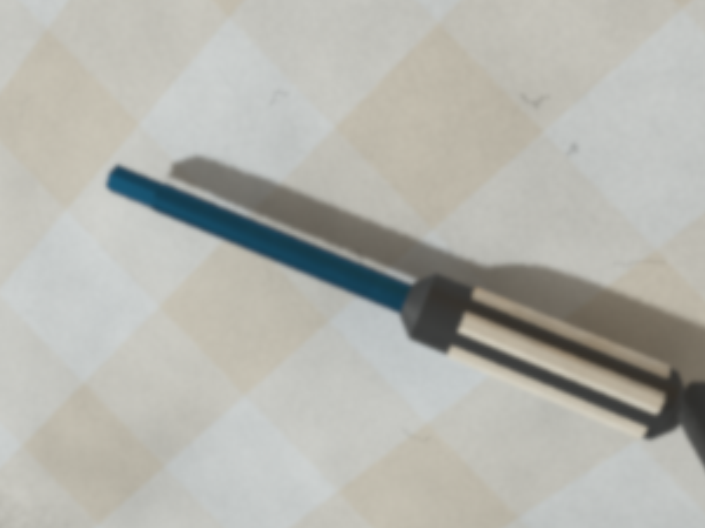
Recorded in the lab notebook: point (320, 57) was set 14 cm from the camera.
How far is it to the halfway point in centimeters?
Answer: 7
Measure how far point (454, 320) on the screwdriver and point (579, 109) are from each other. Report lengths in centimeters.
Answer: 4
